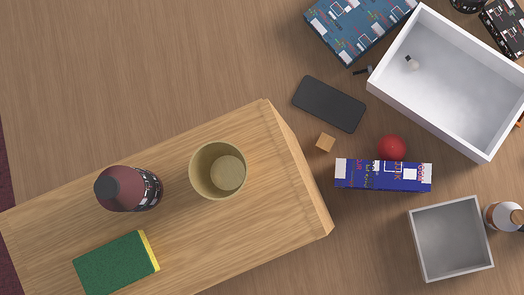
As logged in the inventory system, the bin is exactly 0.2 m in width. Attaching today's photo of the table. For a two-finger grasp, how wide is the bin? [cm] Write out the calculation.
True size ≈ 20.0 cm (given)
So the width is 20.0 cm.
